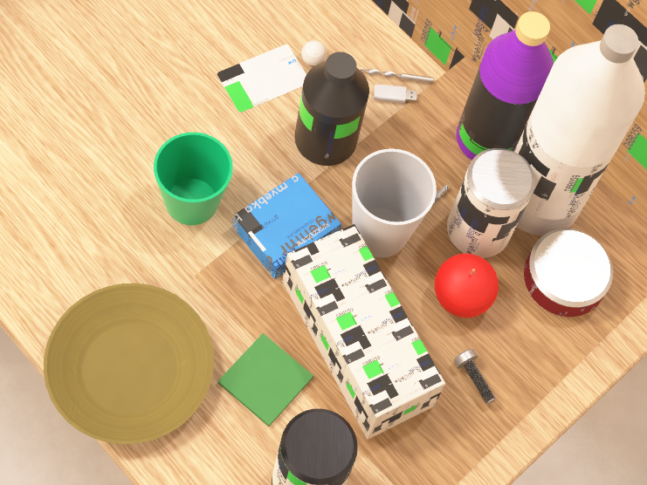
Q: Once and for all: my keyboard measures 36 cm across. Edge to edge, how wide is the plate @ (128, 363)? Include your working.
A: Distance ~ 135.2 cm
Opposite edges: (44, 363), (213, 363)
Size in the image = 213 - 44 = 169 px
Focal length ~ 1460 px
Actual size = distance * size in the image / focal length = 135.2 * 169 / 1460 = 15.6 cm
